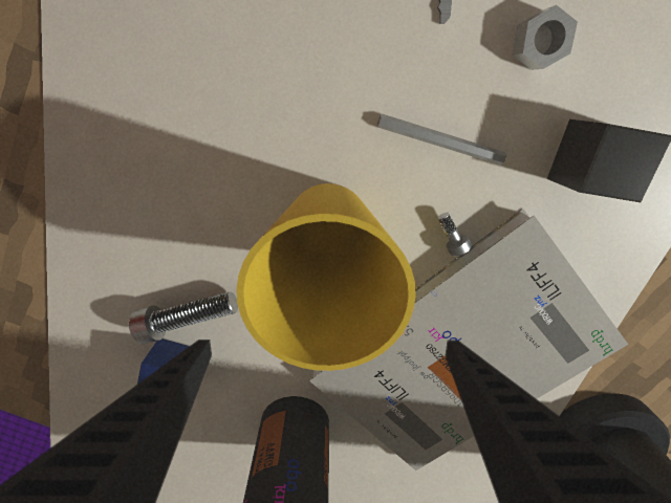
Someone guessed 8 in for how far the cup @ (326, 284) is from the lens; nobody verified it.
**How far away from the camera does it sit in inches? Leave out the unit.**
9.1

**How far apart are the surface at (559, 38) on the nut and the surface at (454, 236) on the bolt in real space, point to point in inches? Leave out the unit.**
4.8

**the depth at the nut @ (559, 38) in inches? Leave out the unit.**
8.1

